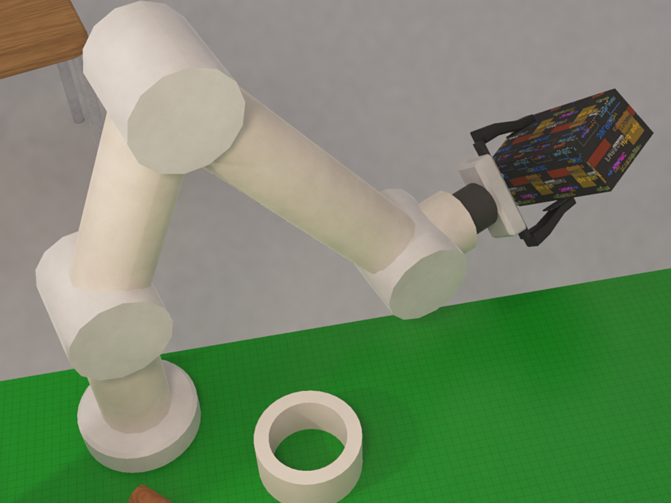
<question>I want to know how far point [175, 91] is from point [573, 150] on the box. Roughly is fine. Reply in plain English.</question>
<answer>In the real scene, point [573, 150] on the box and point [175, 91] are separated by 45 cm, point to point.</answer>
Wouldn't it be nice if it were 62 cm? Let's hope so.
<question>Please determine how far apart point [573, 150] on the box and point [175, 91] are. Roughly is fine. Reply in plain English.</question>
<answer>The 3D distance between point [573, 150] on the box and point [175, 91] comes to 45 cm.</answer>
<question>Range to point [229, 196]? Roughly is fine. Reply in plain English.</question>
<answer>Along the camera's viewing axis, point [229, 196] is 208 cm out.</answer>
